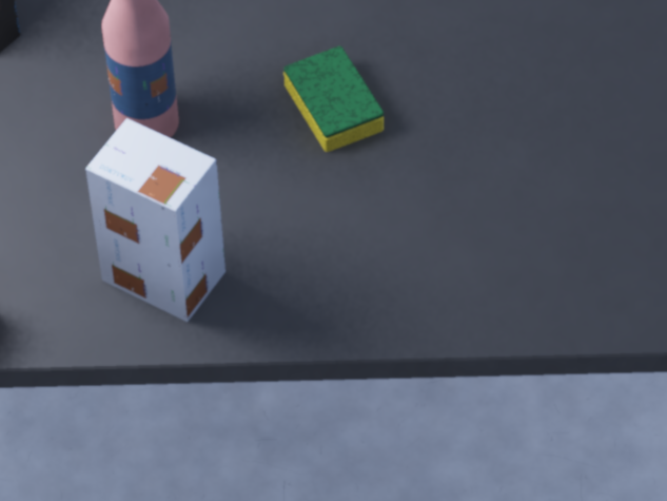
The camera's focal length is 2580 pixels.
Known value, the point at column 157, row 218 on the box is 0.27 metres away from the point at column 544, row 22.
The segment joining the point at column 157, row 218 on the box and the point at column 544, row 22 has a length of 0.27 metres.
